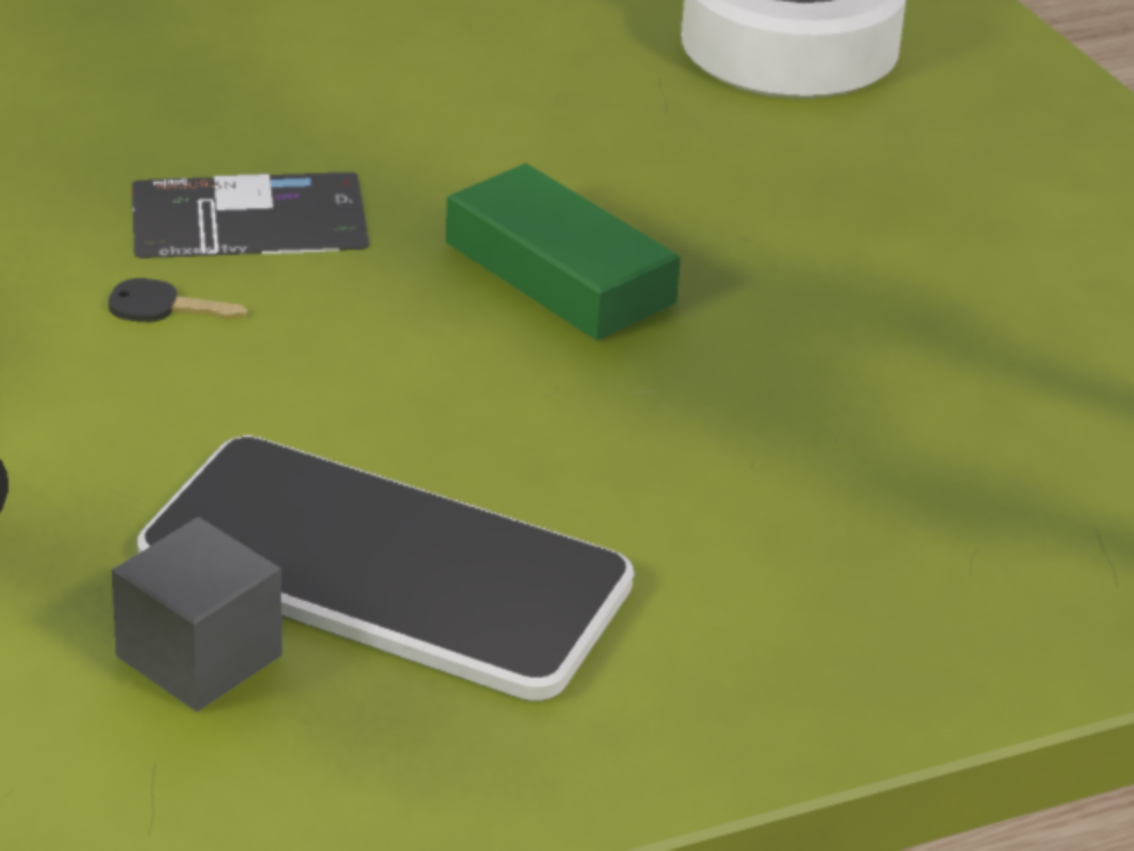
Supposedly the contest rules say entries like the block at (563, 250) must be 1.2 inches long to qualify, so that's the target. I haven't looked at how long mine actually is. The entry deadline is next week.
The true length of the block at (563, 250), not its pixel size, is 3.4 inches.
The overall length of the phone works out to 5.6 inches.
